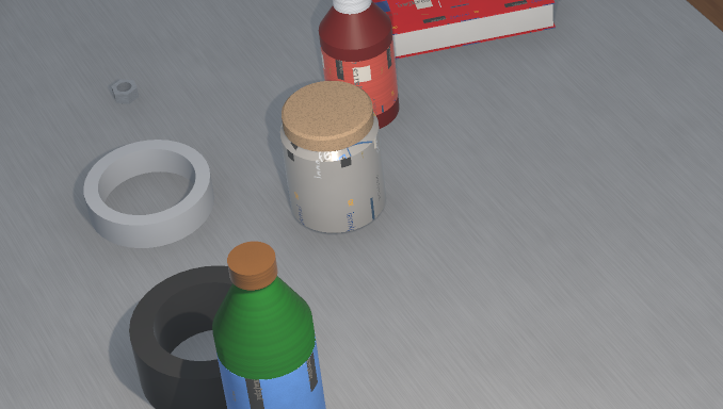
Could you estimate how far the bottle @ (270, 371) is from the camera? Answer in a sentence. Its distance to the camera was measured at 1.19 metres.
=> It's 1.19 metres away.
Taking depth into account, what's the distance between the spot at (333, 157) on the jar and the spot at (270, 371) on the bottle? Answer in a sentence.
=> It comes to 0.24 metres.
